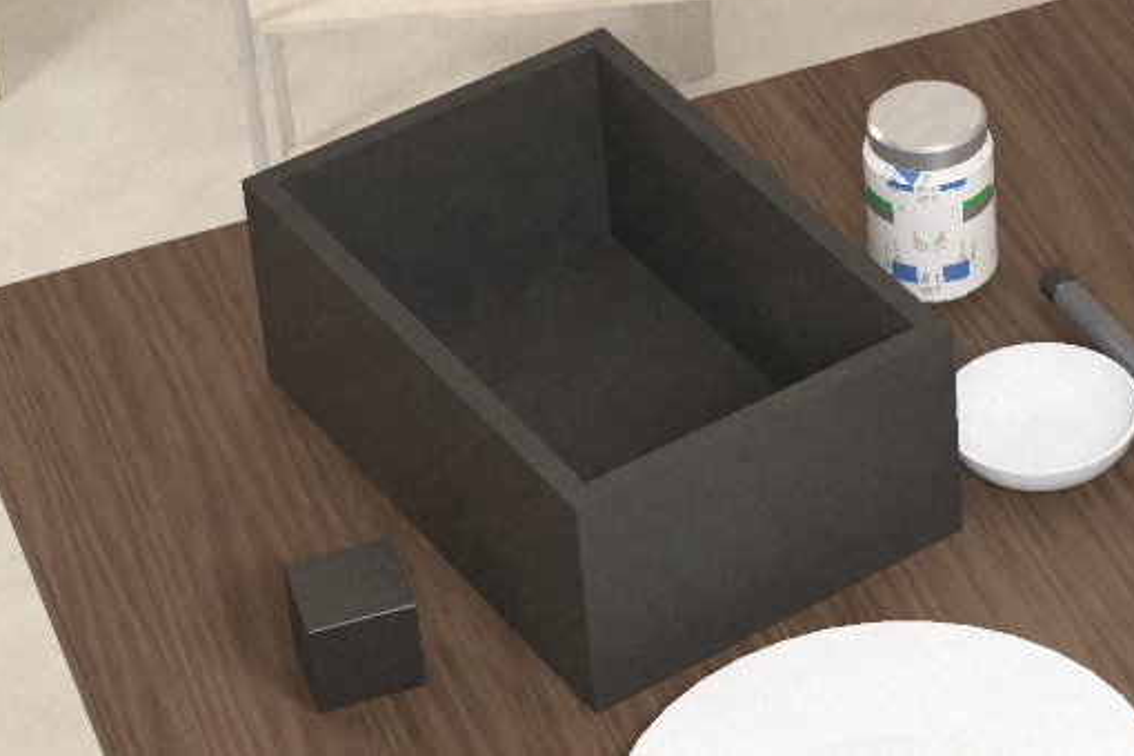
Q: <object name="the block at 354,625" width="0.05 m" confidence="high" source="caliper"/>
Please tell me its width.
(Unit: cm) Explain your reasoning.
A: Real span ≈ 5.0 cm, as given
There's nothing to calculate: the width is 5.0 cm.
